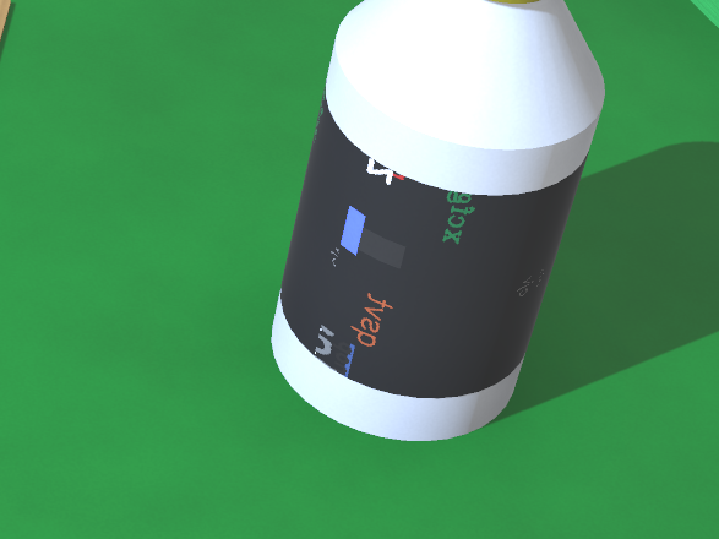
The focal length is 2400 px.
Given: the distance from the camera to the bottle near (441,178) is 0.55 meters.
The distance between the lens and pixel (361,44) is 0.556 meters.
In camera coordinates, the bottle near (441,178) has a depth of 0.55 meters.
